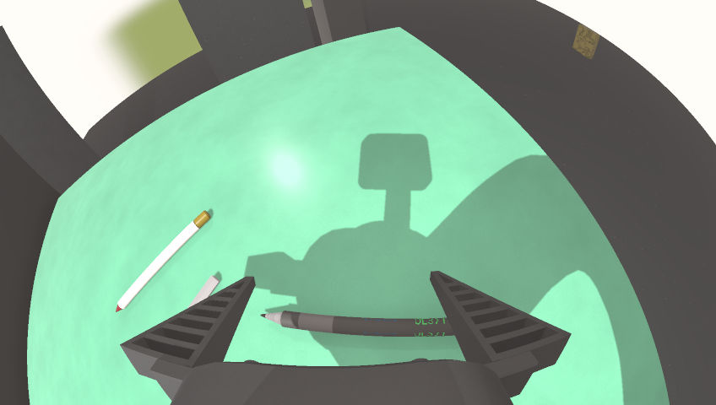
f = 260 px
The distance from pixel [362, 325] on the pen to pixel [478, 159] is 12.7 cm.
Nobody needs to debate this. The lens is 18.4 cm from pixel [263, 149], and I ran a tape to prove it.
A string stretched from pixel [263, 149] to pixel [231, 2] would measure 119.9 cm.
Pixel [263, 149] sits 18.4 cm from the camera.
